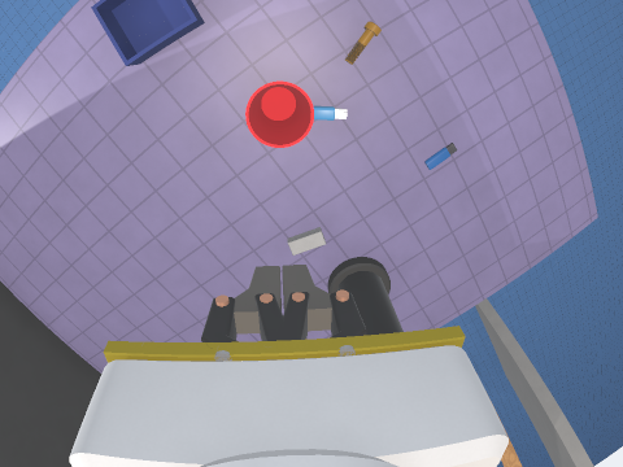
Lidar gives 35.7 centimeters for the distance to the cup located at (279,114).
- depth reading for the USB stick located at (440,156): 38.7 centimeters.
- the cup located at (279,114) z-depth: 35.7 centimeters.
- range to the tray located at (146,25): 30.3 centimeters.
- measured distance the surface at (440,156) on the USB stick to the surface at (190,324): 35.8 centimeters.
